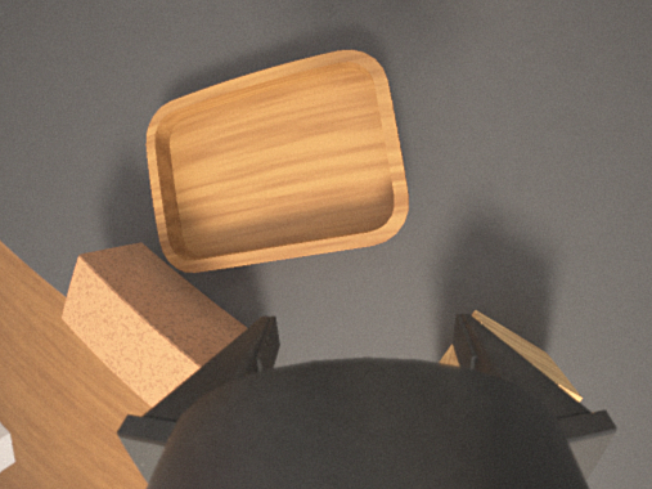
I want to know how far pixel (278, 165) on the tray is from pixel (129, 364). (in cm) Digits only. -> 13.7
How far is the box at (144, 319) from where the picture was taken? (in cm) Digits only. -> 17.7
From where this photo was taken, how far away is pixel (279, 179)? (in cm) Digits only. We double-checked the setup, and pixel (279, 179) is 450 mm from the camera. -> 45
